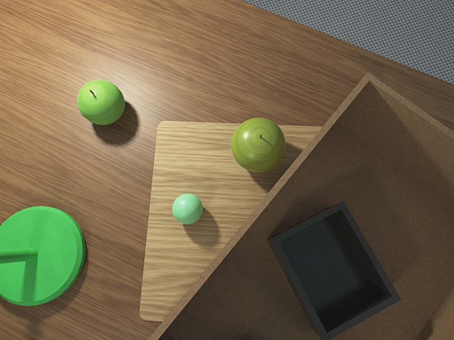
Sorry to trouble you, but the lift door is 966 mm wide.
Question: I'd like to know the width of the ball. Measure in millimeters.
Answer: 37

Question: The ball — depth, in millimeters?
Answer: 396

